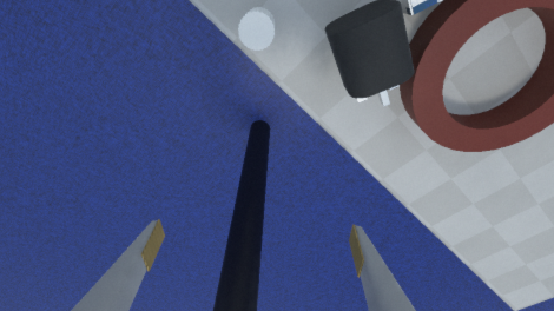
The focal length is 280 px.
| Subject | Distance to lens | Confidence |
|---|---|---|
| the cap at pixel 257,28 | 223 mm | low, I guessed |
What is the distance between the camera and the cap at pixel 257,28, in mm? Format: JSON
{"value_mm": 164}
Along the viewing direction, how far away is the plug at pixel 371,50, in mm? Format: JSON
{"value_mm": 153}
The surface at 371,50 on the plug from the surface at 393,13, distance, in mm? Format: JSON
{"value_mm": 19}
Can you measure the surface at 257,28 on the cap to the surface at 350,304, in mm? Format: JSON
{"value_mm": 2258}
